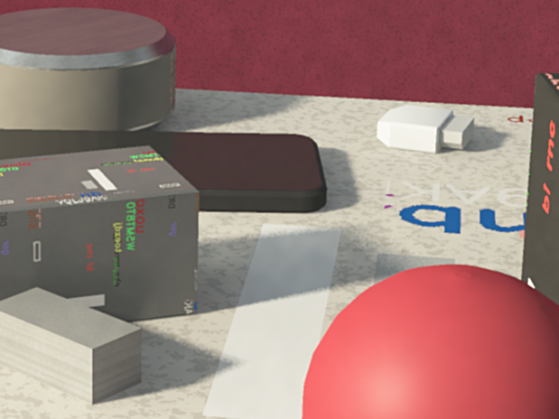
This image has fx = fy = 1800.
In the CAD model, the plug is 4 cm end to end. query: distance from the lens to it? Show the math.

True span: about 4.0 cm (given)
Opposite edges: (377, 123), (471, 135)
Apparent span = sqrt((471 - 377)^2 + (135 - 123)^2) = 95 px
Depth = focal length * true span / apparent span = 1800 * 4.0 / 95 = 75.8 cm
